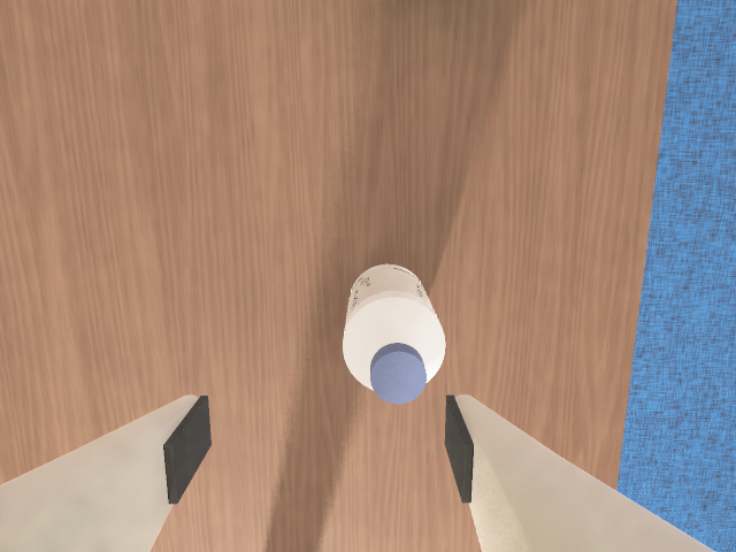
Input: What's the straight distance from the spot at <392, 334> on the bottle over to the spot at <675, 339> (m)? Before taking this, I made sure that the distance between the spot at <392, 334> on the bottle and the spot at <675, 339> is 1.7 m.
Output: 1.7 m
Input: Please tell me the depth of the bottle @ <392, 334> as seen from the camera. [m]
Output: 0.337 m
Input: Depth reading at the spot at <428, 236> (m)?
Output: 0.483 m
